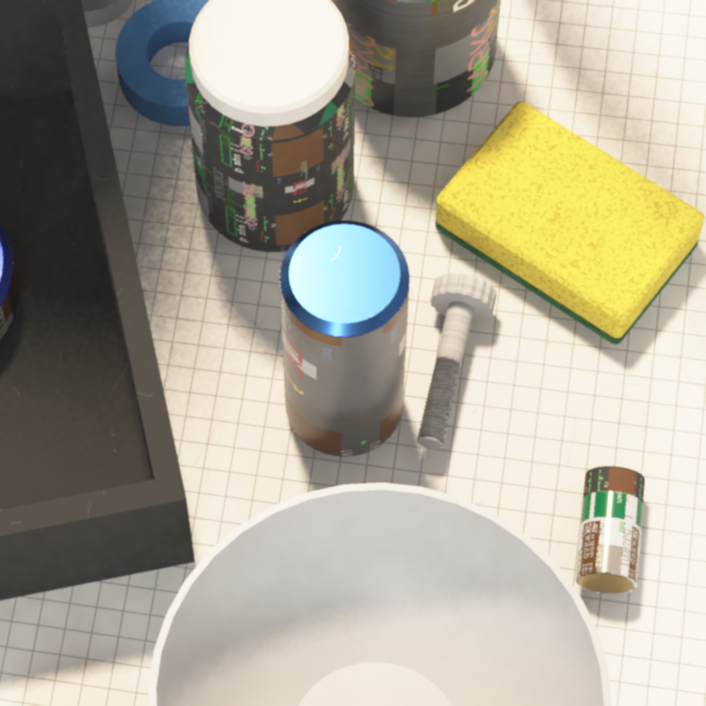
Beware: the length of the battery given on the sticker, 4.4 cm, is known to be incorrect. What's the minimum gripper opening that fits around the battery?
2.5 cm
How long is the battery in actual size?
5.5 cm
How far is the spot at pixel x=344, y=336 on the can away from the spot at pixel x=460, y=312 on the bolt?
13.7 cm
